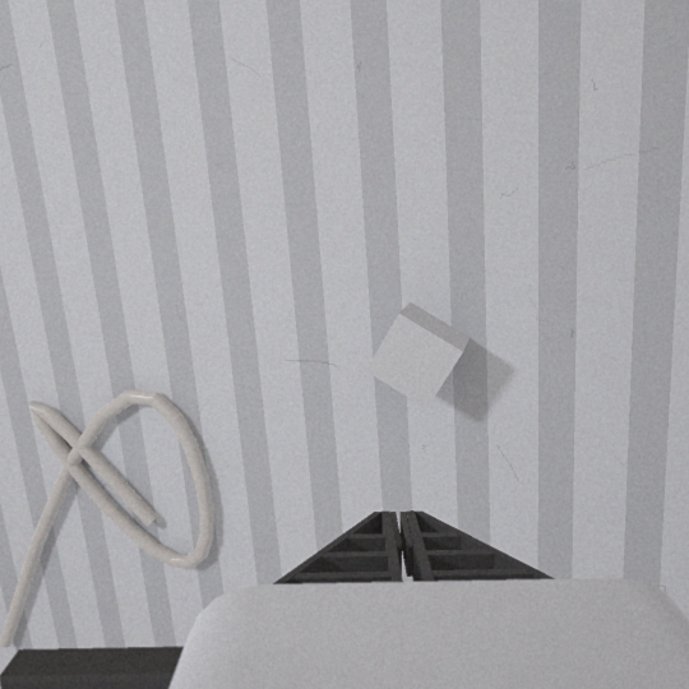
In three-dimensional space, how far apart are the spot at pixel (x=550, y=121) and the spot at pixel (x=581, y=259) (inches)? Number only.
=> 2
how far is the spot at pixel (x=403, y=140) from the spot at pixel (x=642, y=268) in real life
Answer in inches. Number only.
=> 3
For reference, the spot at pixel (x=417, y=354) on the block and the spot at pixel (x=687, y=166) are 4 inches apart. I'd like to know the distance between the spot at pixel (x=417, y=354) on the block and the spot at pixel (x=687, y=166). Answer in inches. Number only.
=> 4
